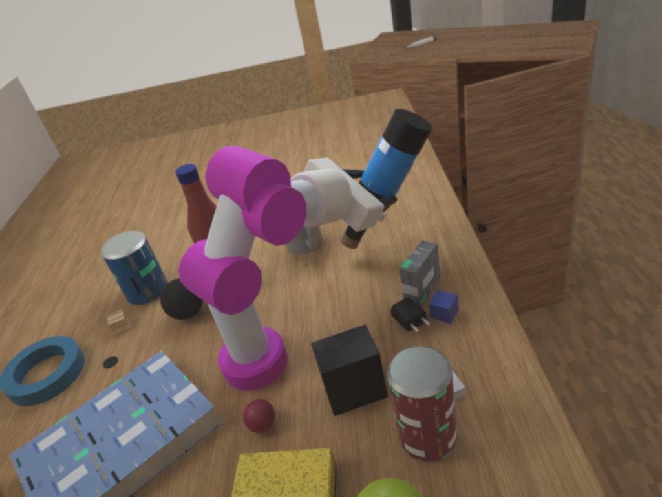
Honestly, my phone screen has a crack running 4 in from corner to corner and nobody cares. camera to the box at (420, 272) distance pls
29.2 in

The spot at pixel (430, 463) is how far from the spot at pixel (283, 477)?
6.4 in

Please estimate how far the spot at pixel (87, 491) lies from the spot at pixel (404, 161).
22.6 in

